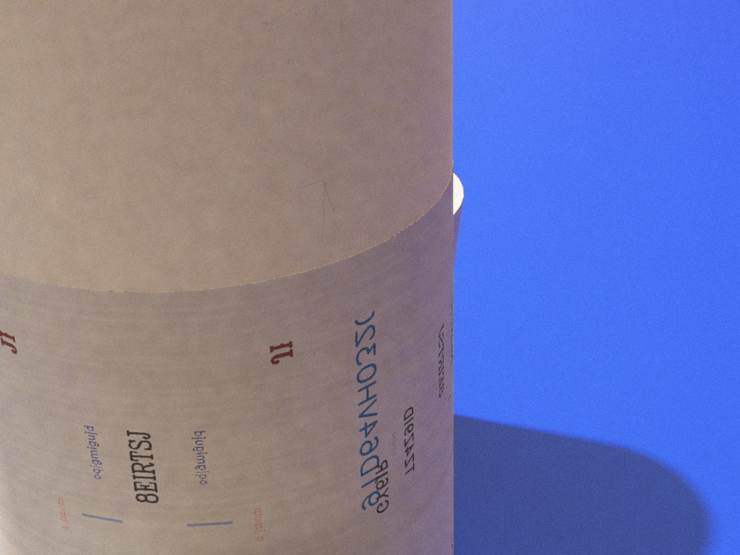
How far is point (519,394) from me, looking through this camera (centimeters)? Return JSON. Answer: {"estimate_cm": 45.2}
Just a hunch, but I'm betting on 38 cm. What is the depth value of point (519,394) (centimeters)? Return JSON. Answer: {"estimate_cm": 45.2}
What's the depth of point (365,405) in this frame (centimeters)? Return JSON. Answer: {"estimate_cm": 22.2}
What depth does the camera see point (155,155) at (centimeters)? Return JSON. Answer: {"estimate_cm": 19}
